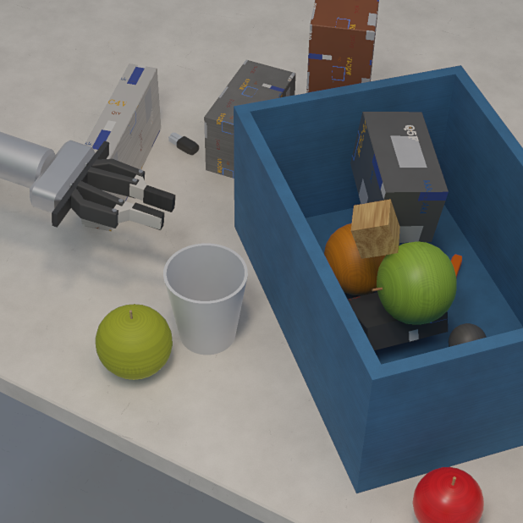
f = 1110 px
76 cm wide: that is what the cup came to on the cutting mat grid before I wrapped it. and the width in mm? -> That 76 cm doesn't fit this picture. I'd estimate 76mm.
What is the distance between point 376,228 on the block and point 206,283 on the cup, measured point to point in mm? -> 203mm
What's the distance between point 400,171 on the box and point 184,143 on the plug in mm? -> 342mm
